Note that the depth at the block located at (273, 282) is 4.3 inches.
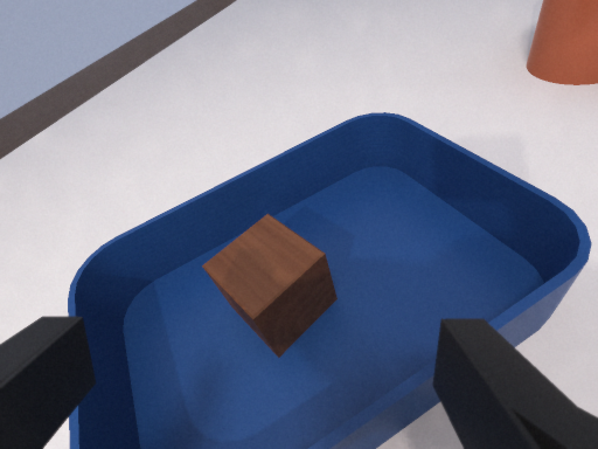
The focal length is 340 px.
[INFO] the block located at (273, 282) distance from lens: 4.3 inches
